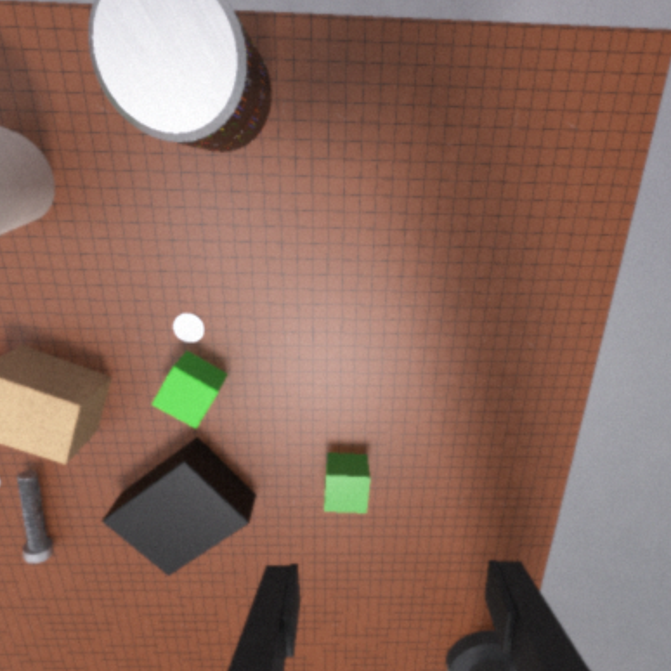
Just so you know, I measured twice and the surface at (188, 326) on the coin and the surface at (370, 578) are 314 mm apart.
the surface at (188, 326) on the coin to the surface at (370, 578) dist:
314 mm
